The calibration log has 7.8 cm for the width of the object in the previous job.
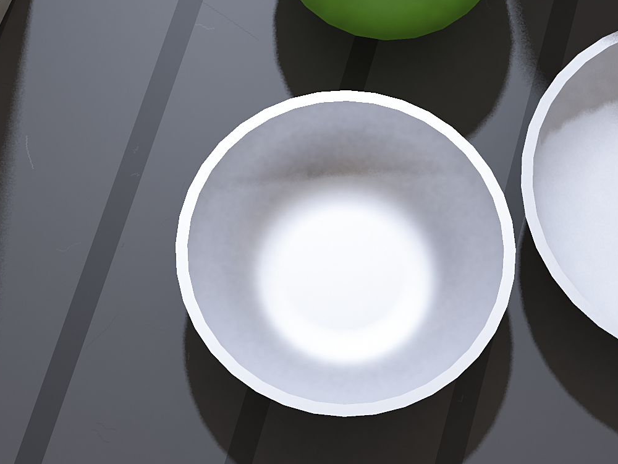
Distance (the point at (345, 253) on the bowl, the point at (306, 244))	1.1 cm
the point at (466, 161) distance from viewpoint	33.8 cm
